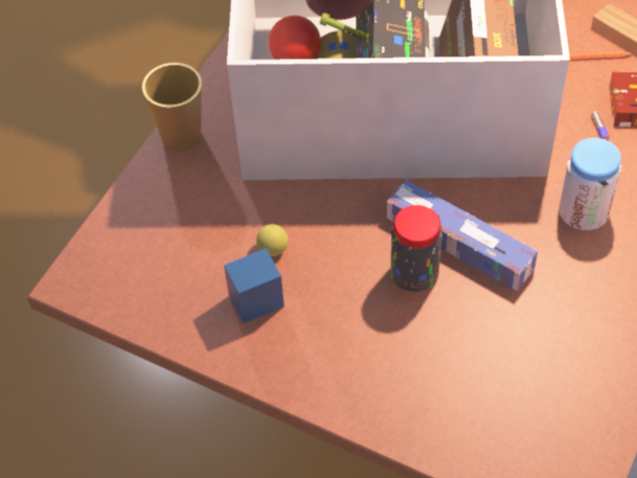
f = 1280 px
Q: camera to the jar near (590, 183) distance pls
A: 1.54 m
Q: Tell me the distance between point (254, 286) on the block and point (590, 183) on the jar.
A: 0.42 m
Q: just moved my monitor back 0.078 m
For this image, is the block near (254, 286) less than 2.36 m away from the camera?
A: yes
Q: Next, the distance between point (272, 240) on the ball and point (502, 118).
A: 0.32 m
